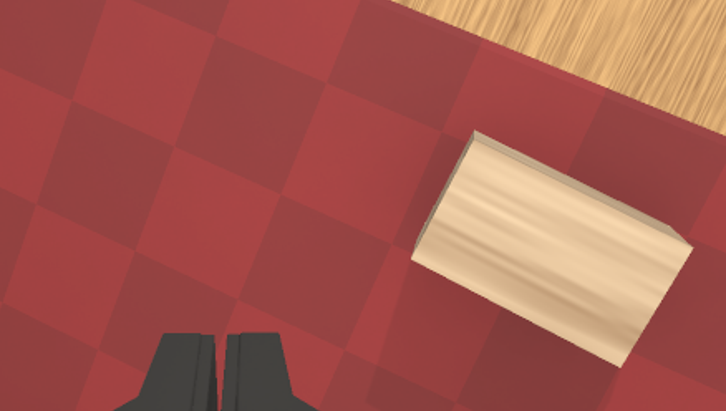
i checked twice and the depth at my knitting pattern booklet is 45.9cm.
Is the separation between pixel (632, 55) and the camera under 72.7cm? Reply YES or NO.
NO.
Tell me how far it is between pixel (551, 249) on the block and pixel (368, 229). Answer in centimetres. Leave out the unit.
4.5
